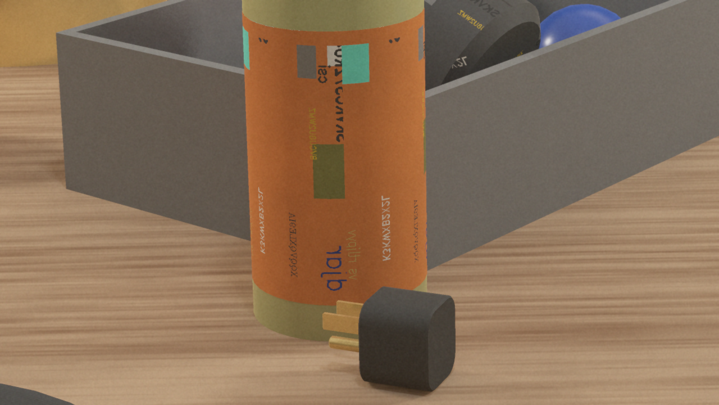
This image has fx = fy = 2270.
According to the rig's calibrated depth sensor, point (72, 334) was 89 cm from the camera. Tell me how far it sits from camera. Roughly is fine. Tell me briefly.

89 cm, as you mentioned.

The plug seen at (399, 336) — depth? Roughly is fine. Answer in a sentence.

It's 82 cm away.

